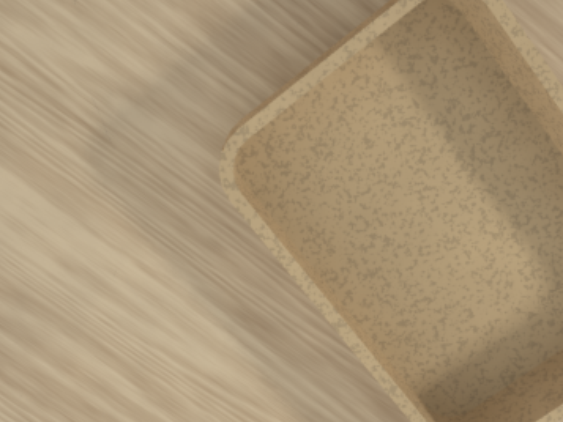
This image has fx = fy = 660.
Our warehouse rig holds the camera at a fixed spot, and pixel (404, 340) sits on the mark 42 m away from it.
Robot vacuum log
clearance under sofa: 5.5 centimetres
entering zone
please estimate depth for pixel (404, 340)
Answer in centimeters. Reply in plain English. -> 42 m can't be right. It looks like about 42 centimetres.
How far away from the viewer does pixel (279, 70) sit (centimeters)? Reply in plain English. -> It's about 38.1 centimetres away.
